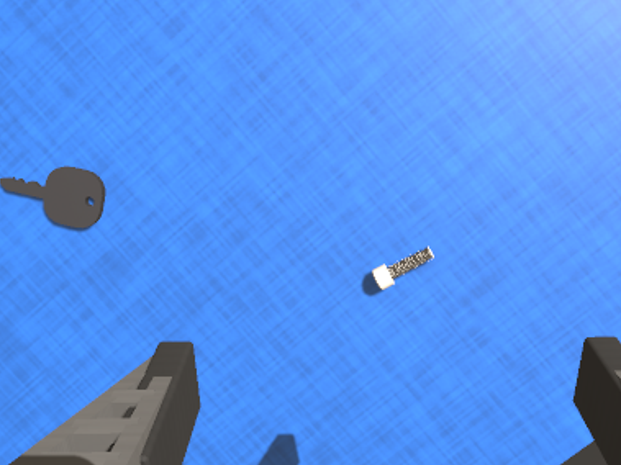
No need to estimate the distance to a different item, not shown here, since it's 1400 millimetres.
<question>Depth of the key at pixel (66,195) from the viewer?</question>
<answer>About 258 millimetres</answer>
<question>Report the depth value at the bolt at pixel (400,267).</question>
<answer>About 241 millimetres</answer>
